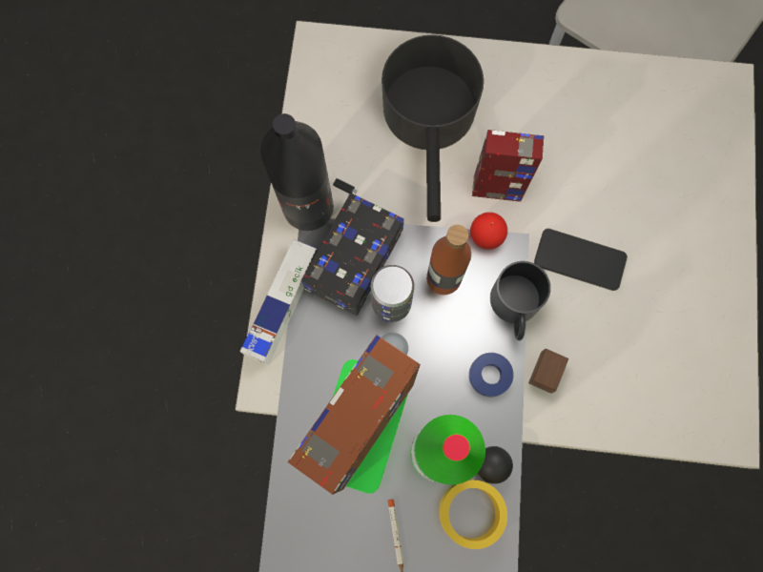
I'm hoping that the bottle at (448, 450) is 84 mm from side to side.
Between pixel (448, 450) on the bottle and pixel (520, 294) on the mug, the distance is 431 mm.
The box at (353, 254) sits 1178 mm from the camera.
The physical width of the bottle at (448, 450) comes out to 94 mm.
